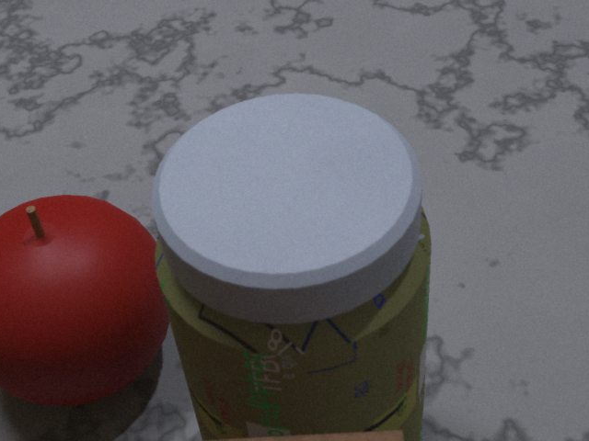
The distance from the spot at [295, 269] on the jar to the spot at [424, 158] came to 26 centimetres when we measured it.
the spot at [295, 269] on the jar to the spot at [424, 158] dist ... 26 centimetres.
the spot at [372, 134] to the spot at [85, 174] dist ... 26 centimetres.
